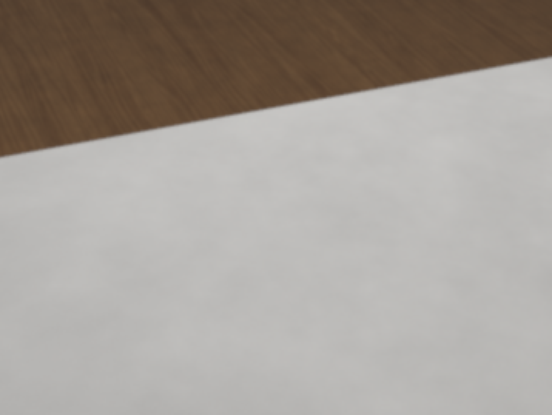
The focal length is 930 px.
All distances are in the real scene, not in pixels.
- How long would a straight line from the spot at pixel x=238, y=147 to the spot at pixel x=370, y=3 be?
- About 71.3 inches, straight-line.
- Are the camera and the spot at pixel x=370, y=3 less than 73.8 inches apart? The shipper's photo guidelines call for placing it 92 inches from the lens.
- no
